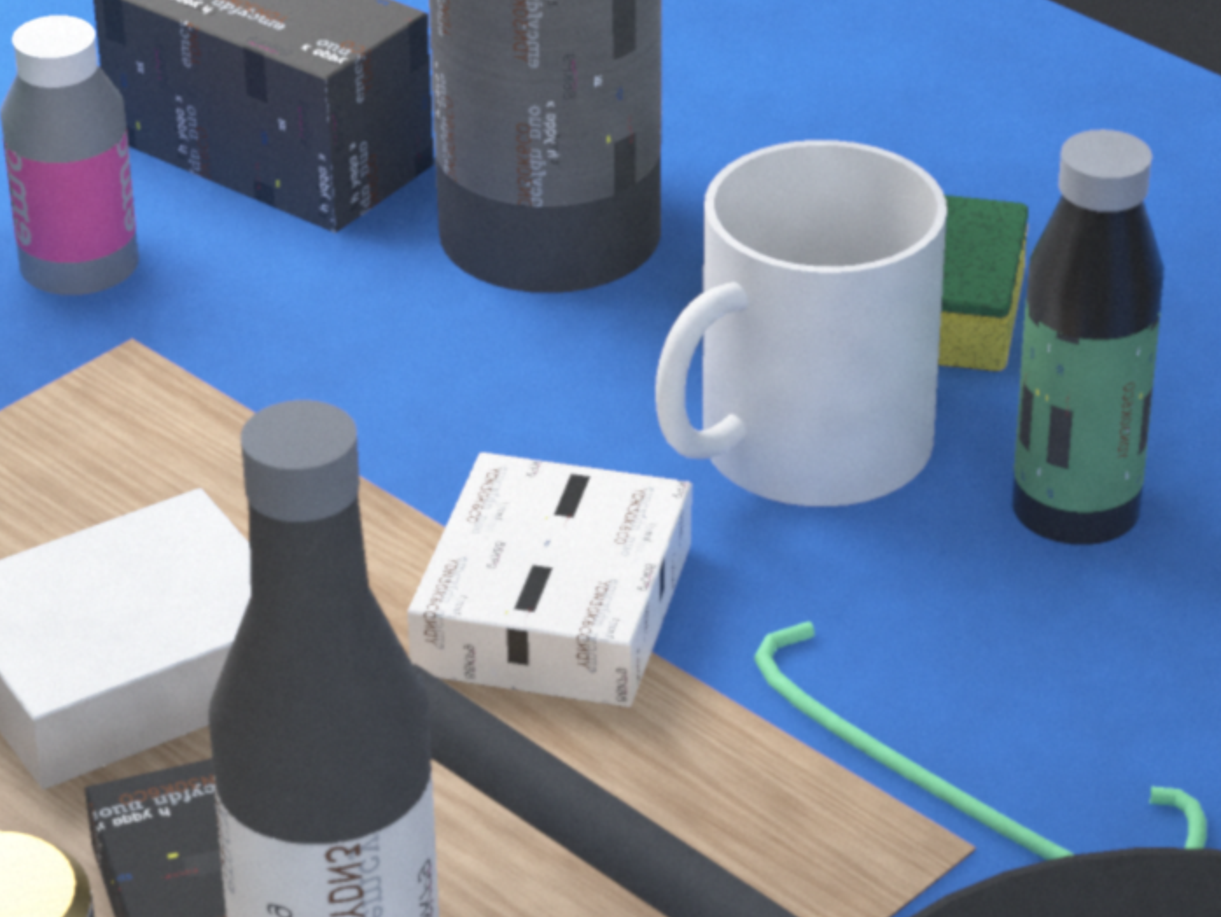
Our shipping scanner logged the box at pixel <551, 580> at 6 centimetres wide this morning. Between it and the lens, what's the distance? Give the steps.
Actual size = 6.0 cm (as stated)
Endpoints: (432, 560), (670, 596)
Size in the image = sqrt((670 - 432)^2 + (596 - 560)^2) = 241 px
Focal length ≈ 3640 px
Depth = focal length * actual size / size in the image = 3640 * 6.0 / 241 = 90.6 cm
